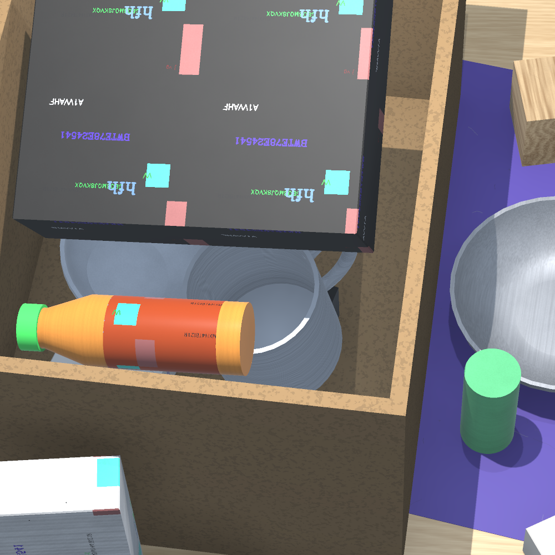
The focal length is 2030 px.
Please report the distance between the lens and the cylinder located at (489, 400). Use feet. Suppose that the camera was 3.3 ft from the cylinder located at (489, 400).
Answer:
3.3 ft
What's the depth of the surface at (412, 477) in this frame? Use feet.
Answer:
approx. 3.4 ft
